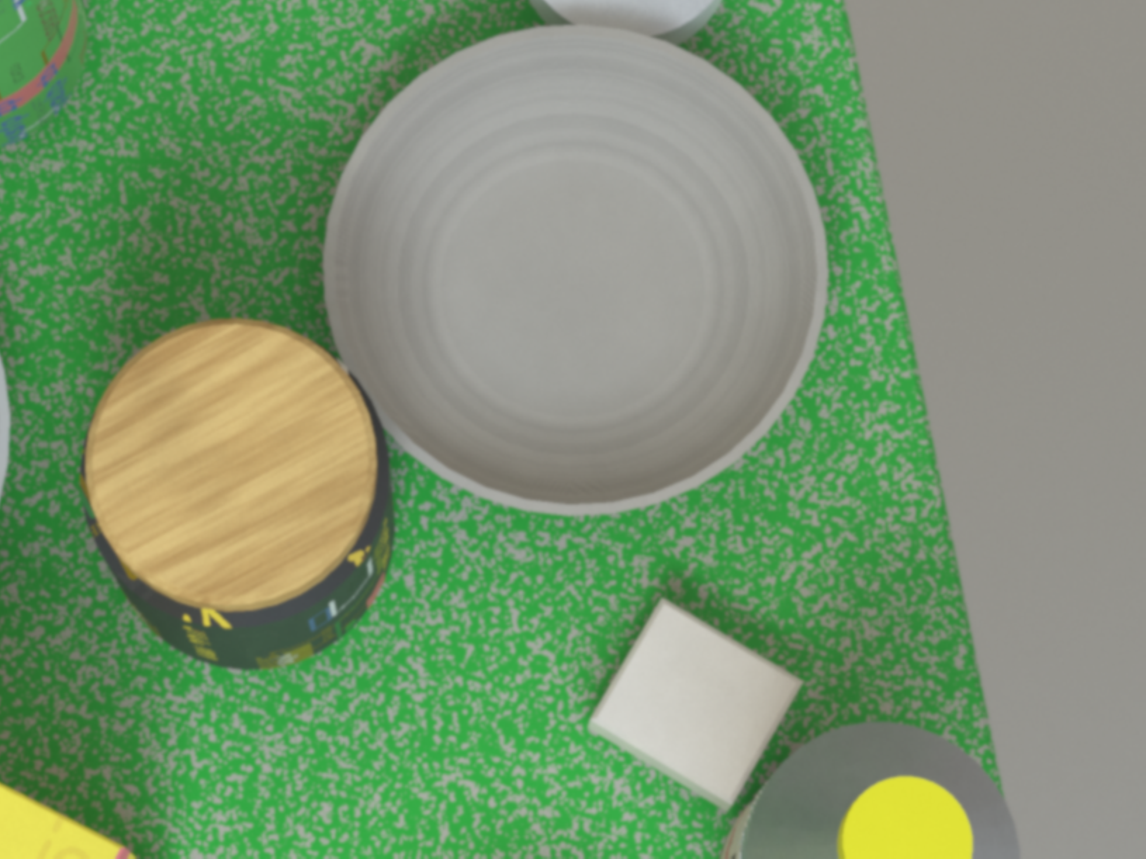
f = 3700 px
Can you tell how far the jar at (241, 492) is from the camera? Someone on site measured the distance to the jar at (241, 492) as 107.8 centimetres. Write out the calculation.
Distance from the camera = 107.8 cm, as given
There's nothing to calculate: the depth is 107.8 cm.
